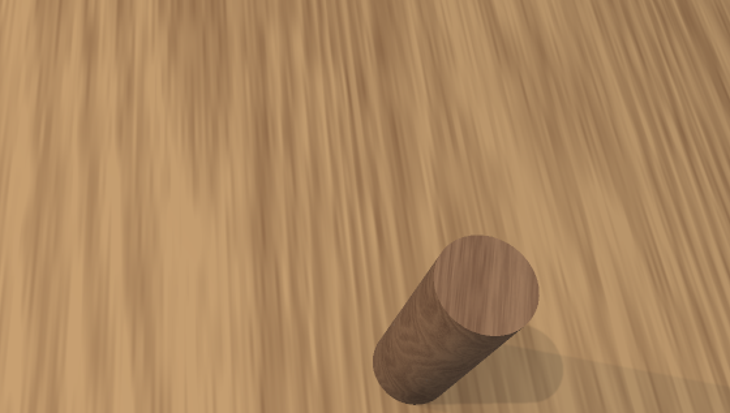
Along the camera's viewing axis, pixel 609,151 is 282 mm out.
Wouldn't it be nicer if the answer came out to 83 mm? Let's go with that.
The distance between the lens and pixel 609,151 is 282 mm.
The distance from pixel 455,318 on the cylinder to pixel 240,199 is 104 mm.
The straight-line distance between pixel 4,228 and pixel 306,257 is 97 mm.
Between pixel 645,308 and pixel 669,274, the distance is 18 mm.
